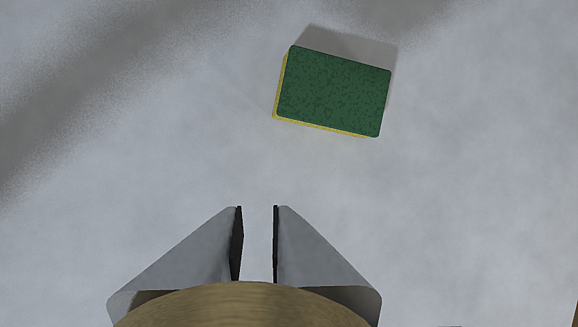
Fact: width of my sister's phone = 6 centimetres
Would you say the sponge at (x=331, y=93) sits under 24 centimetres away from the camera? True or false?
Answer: False
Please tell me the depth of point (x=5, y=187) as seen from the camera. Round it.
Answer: 28 centimetres
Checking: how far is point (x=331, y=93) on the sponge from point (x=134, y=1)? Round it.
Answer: 18 centimetres
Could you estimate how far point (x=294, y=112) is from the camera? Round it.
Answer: 29 centimetres
